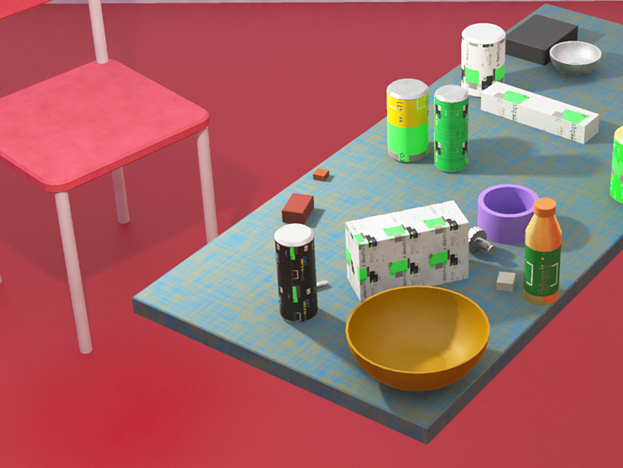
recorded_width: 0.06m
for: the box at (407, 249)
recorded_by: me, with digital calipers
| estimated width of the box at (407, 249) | 0.06m |
